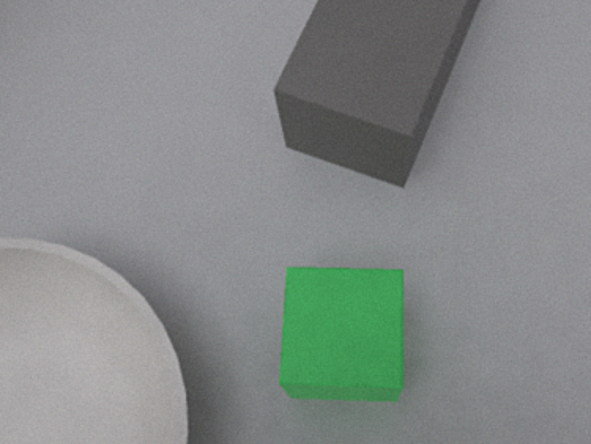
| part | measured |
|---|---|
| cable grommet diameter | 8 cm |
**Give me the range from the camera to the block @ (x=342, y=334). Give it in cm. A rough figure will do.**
18 cm.

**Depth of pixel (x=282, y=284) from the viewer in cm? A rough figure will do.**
22 cm.

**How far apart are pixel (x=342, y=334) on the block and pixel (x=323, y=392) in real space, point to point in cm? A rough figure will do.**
2 cm.

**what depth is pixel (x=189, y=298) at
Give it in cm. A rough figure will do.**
22 cm.

